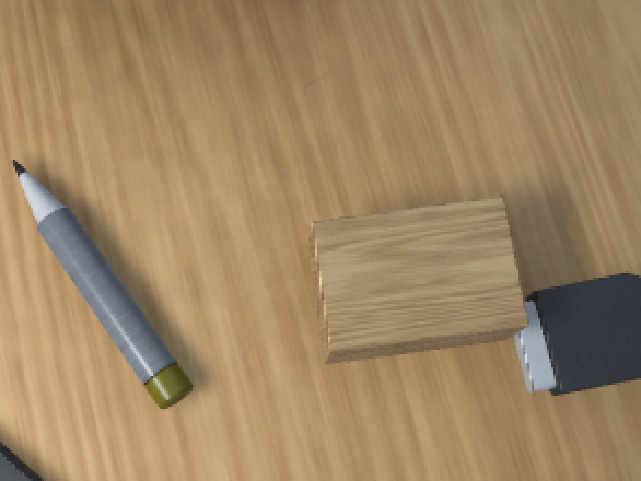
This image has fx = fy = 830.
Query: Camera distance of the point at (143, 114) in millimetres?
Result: 302 millimeters
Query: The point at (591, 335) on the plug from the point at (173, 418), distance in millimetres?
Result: 141 millimeters
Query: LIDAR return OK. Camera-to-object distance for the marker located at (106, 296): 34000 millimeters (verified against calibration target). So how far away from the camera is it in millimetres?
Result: It looks closer to 269 millimeters, so I'd double-check that 34000 millimeters.
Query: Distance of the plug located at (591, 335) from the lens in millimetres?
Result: 275 millimeters
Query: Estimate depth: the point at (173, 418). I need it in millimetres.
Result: 272 millimeters
